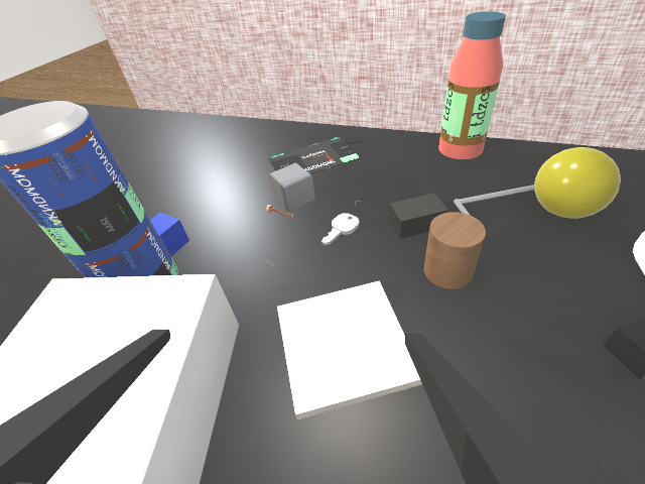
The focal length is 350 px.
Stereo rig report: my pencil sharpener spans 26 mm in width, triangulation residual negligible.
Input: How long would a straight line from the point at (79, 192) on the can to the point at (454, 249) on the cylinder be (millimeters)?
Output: As the crow flies, the point at (79, 192) on the can to the point at (454, 249) on the cylinder is 212 mm.
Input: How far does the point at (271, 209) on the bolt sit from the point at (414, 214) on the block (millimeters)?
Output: Straight-line distance, the point at (414, 214) on the block to the point at (271, 209) on the bolt: 125 mm.
